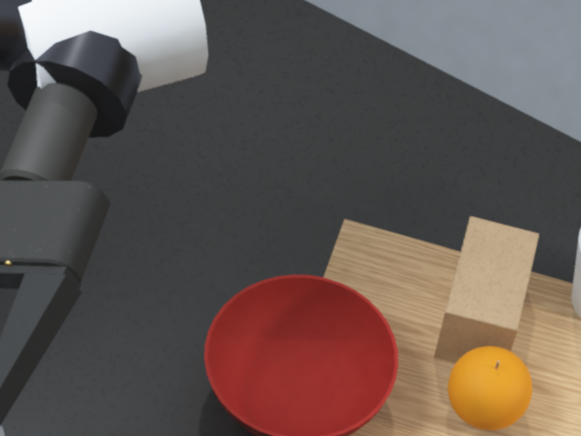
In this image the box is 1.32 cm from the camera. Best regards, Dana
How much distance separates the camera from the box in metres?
It looks closer to 1.32 metres, so I'd double-check that 1.32 cm.

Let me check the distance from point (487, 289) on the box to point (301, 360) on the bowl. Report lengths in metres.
0.18 metres

